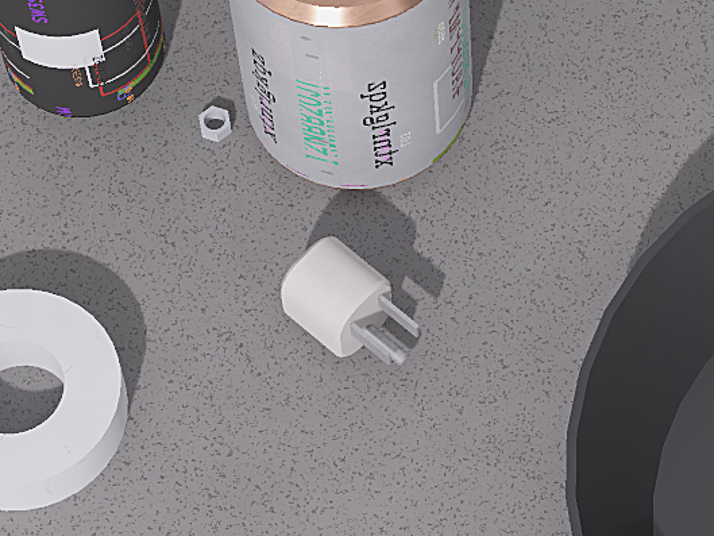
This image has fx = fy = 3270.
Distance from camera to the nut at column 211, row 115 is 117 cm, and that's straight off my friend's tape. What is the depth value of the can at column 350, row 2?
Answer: 105 cm
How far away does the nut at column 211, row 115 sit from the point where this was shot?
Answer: 117 cm
